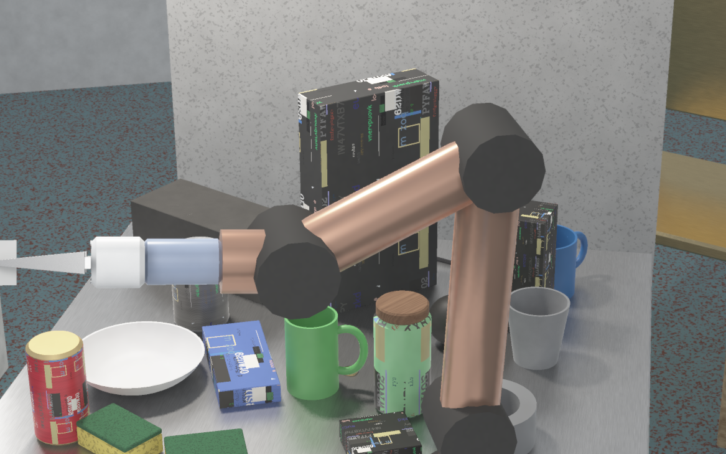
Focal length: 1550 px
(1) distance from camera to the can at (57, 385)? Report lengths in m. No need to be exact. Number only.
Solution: 1.8
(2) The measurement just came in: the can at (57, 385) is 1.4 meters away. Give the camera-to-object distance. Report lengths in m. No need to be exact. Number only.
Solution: 1.4
